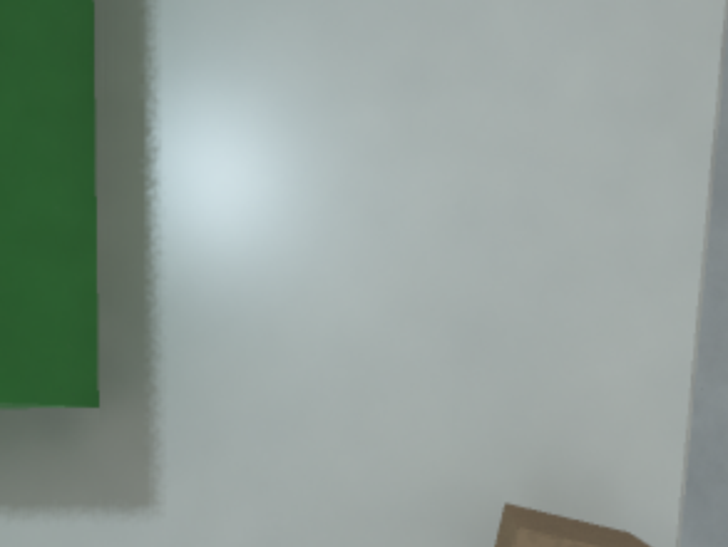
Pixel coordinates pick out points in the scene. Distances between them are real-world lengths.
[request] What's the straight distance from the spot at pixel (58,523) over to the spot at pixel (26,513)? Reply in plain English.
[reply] Measured point to point, the spot at pixel (58,523) and the spot at pixel (26,513) are 11 mm apart.
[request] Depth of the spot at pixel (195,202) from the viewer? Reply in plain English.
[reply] The range from the camera to the spot at pixel (195,202) is 298 mm.
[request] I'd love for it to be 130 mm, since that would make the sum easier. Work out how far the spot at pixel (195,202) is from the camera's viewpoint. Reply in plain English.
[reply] Relative to the camera, the spot at pixel (195,202) sits at a depth of 298 mm.
